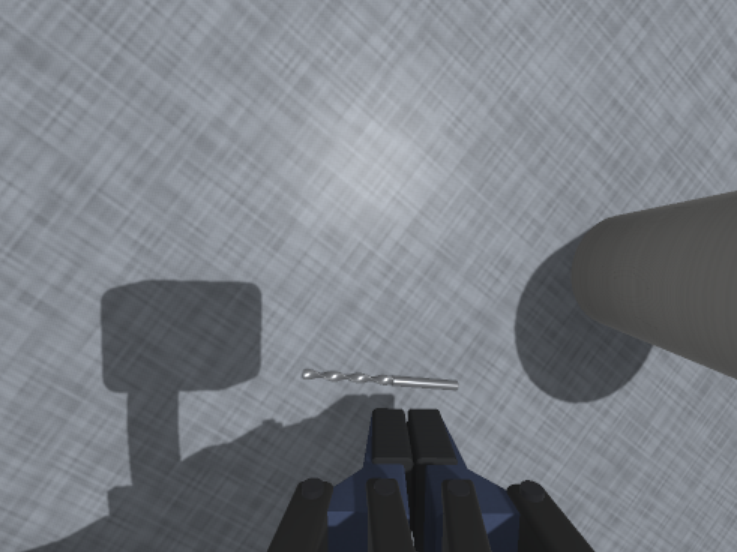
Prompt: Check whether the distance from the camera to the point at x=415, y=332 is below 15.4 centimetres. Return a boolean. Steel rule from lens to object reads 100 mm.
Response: true

